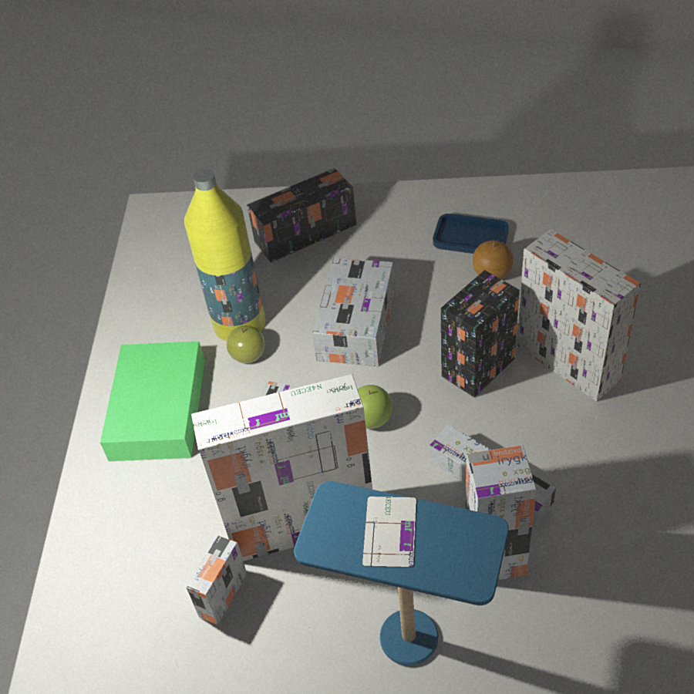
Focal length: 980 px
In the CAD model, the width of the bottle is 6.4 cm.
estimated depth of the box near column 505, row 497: 85.8 cm
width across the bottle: 6.4 cm
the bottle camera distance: 109.3 cm
